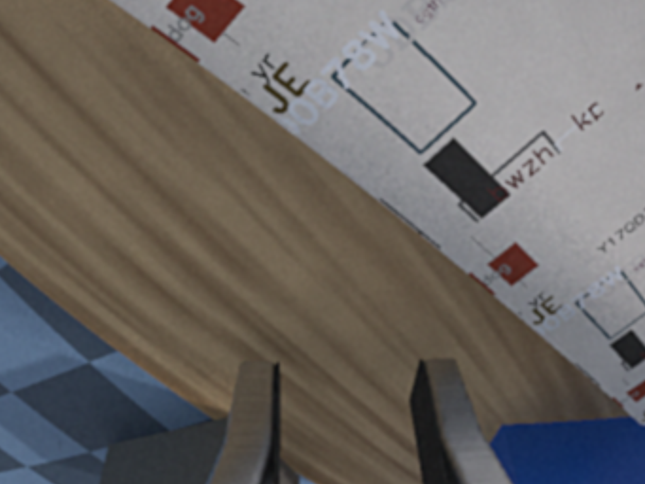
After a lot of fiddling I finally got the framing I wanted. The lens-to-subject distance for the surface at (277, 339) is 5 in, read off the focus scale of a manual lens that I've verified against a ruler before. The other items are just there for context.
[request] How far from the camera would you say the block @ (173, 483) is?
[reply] 5 in
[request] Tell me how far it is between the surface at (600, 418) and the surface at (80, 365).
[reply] 6 in
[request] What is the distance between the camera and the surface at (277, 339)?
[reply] 5 in
